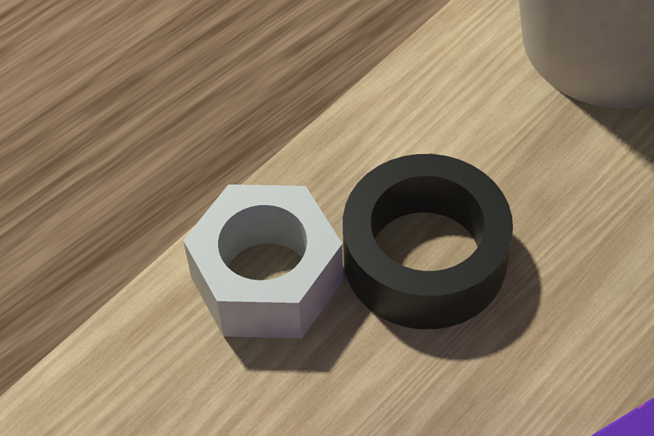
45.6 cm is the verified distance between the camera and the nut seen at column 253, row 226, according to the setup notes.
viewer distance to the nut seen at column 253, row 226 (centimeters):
45.6
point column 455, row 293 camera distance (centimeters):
42.8
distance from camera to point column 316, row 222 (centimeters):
44.2
